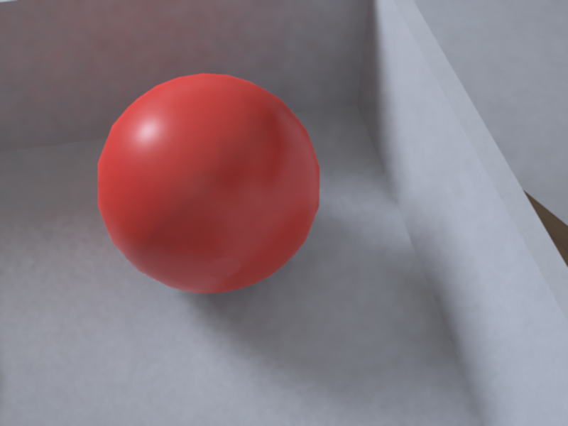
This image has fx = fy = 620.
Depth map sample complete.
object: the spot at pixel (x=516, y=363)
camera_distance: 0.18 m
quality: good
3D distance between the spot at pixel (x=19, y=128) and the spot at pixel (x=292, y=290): 0.148 m.
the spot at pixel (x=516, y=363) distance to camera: 0.18 m.
